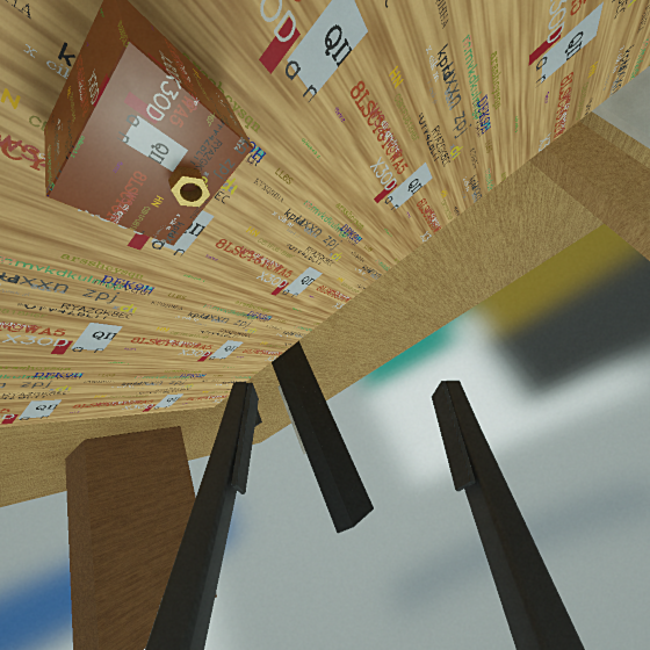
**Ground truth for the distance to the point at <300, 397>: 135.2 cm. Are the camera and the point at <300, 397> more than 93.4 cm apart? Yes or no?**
yes

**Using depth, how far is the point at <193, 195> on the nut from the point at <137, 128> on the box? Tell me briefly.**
3.1 cm

